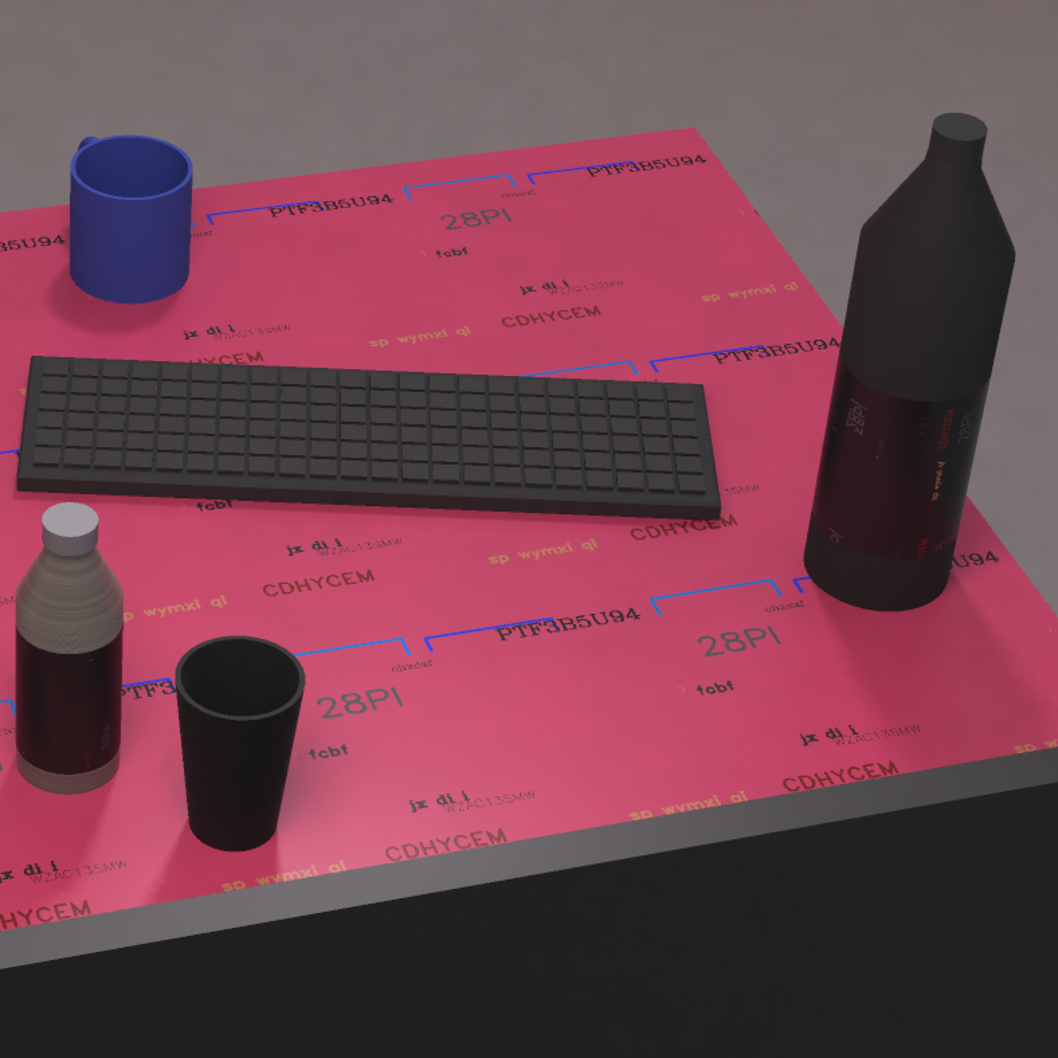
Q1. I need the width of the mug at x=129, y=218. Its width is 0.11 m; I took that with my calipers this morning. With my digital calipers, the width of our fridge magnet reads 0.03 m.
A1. 0.11 m

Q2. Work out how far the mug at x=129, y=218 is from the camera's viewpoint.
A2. 3.16 m

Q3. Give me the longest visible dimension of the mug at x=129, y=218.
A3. 0.16 m

